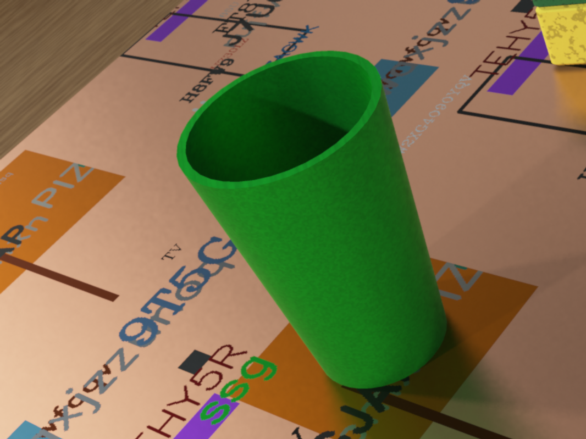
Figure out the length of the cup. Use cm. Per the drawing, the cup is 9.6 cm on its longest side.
9.6 cm
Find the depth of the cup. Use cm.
~32.6 cm
